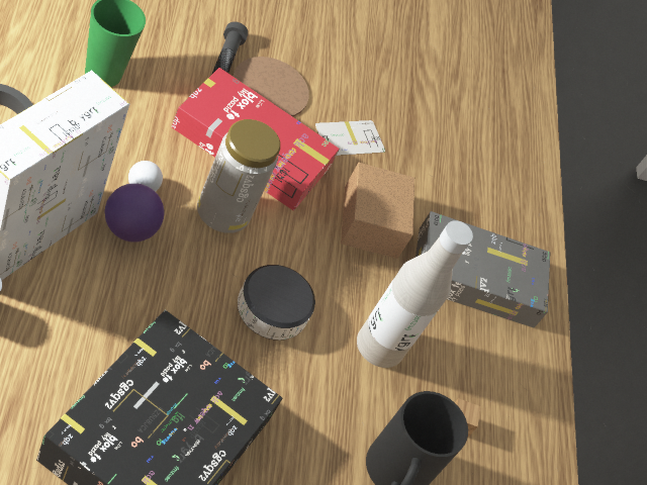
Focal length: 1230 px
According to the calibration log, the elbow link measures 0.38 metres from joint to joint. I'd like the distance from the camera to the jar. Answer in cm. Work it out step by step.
Actual span: about 6.5 cm
Endpoints: (212, 164), (265, 187)
Apparent span = sqrt((265 - 212)^2 + (187 - 164)^2) = 58 px
Depth = focal length * actual span / apparent span = 1230 * 6.5 / 58 = 137.8 cm
